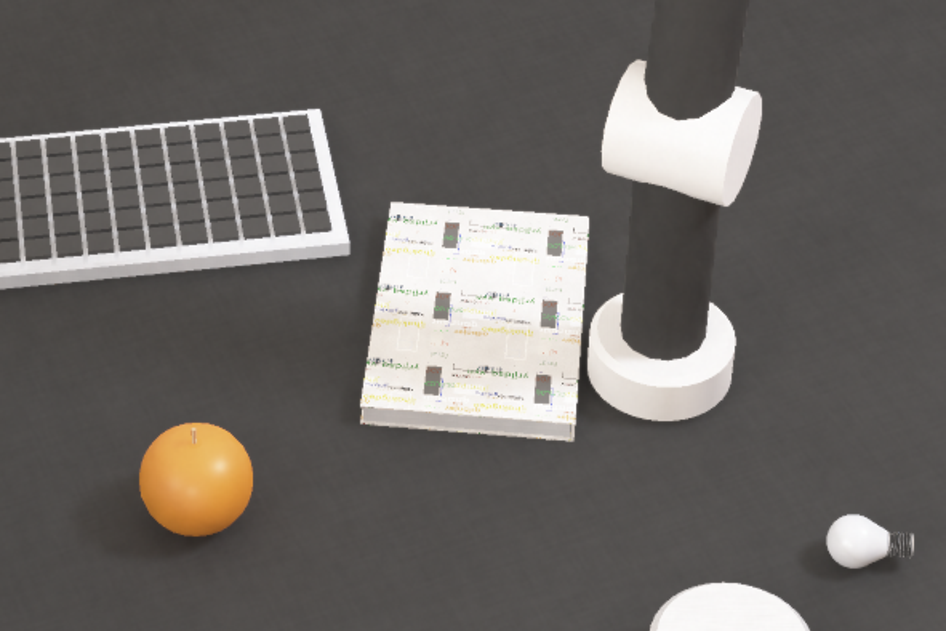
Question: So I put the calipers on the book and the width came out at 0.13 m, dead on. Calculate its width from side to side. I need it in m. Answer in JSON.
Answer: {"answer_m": 0.13}

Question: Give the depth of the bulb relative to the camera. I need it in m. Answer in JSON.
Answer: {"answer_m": 1.65}

